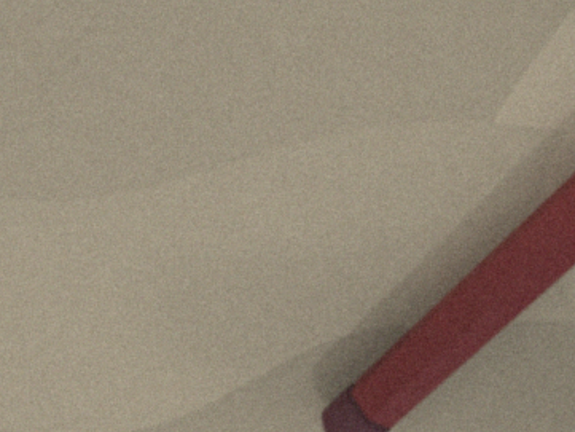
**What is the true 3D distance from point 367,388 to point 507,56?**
I get 5.7 cm.

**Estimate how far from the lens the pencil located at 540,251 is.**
11.5 cm.

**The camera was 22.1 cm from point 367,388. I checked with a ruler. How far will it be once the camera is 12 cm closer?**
It works out to 10.1 cm.

